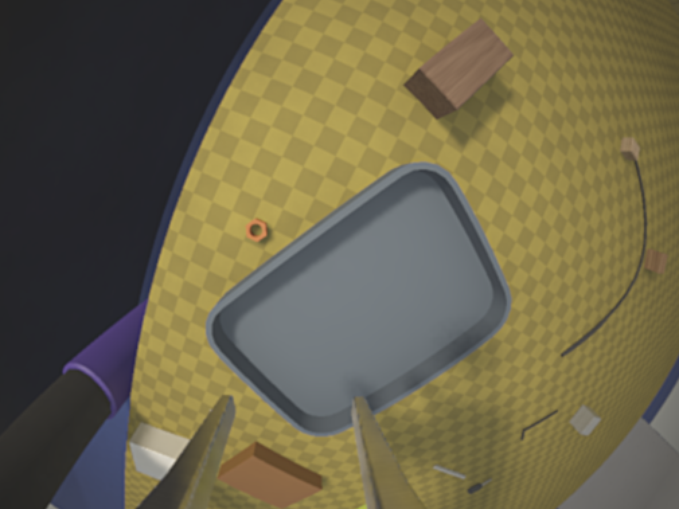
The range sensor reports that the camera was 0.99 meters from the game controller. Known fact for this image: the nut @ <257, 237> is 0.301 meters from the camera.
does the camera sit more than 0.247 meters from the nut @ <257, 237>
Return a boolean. true
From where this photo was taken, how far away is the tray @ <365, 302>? The camera is 0.336 meters from the tray @ <365, 302>.
